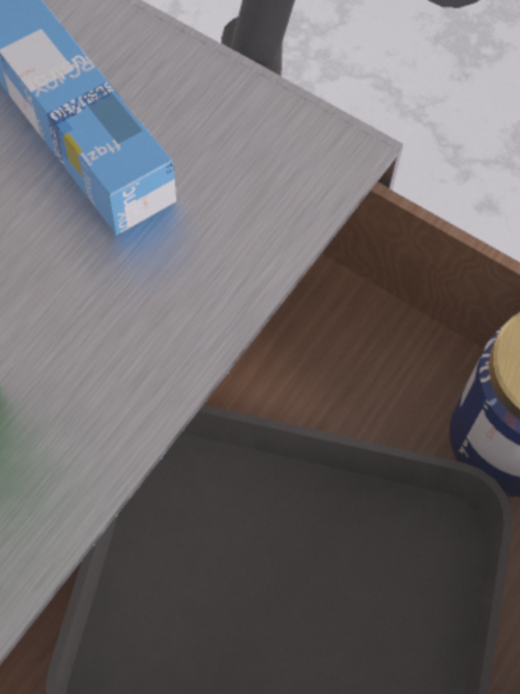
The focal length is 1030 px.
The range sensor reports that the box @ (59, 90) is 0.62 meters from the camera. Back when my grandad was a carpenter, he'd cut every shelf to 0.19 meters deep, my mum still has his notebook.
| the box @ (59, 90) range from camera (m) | 0.62 |
